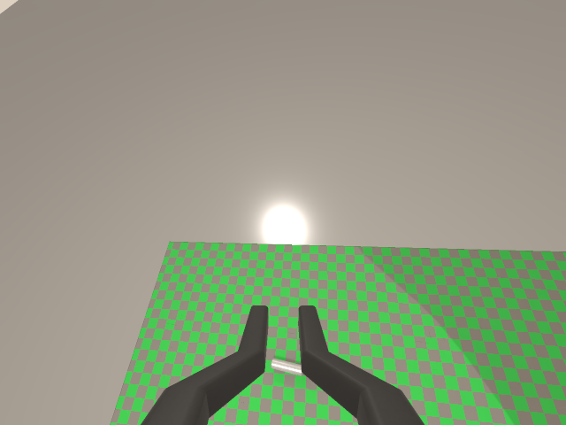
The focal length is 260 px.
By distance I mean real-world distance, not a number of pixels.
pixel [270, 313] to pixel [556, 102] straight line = 93.3 inches
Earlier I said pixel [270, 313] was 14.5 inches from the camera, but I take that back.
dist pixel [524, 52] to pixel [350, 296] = 106.3 inches
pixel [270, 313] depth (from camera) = 15.7 inches
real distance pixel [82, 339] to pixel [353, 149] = 70.4 inches
